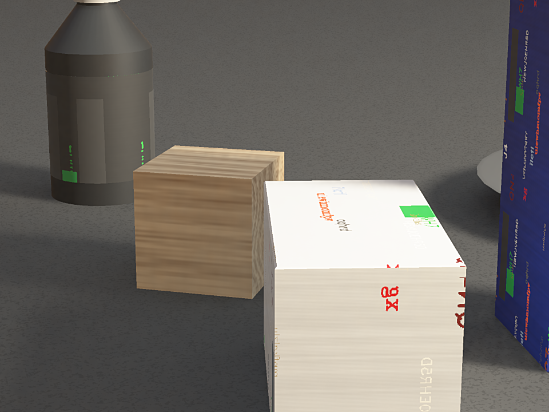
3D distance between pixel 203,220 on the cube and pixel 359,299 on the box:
20.3 cm
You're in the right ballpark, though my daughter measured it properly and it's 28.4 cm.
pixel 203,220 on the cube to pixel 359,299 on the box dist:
28.4 cm
